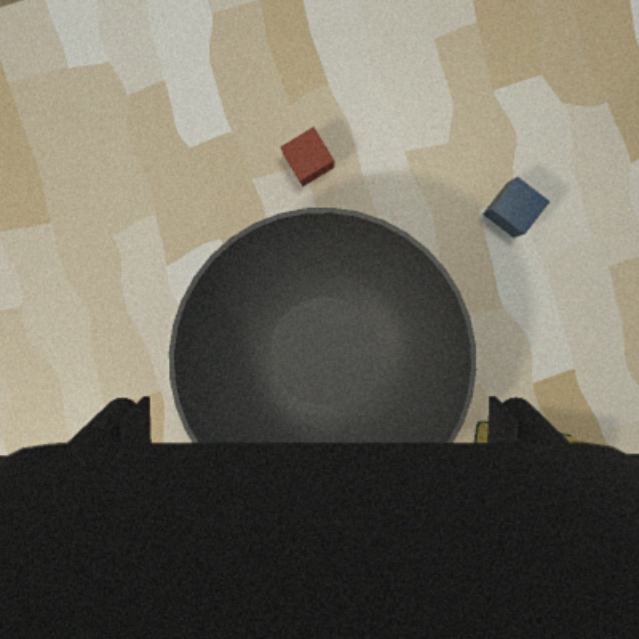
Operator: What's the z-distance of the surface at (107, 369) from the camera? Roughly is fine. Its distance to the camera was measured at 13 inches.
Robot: 13 inches
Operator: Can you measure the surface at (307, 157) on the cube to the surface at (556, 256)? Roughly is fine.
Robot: ~5 inches
